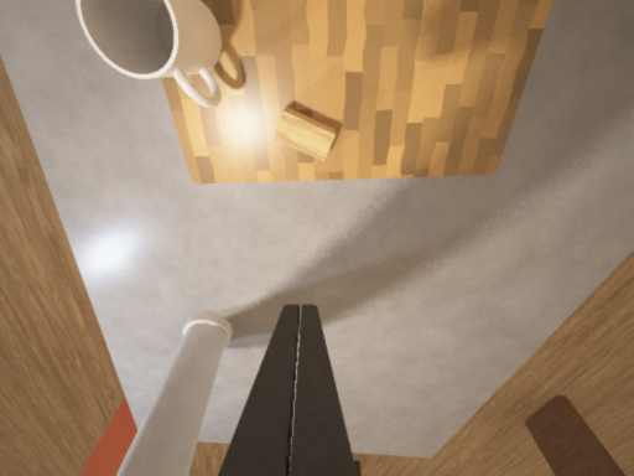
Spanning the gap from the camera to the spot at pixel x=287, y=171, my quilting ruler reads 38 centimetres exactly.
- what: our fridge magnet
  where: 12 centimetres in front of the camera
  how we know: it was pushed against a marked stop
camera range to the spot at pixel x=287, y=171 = 38 centimetres
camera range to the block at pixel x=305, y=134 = 32 centimetres
